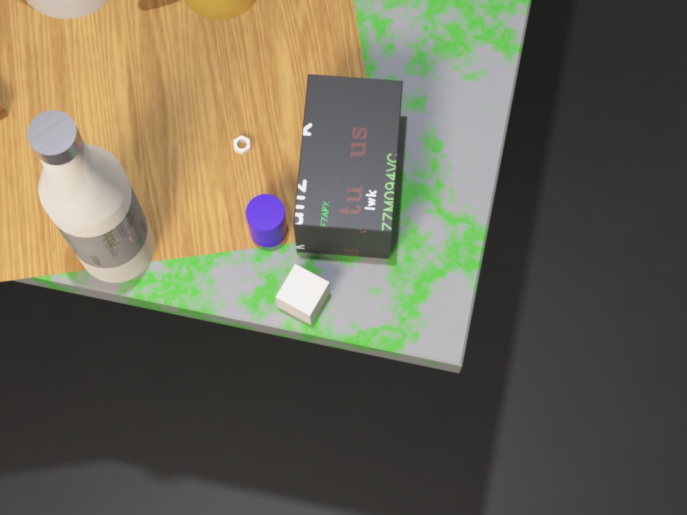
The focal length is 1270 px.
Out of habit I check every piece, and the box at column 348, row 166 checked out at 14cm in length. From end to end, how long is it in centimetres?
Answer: 14 cm
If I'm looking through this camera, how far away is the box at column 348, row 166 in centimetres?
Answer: 96.6 cm
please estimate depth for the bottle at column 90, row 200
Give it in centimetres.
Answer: 85.9 cm
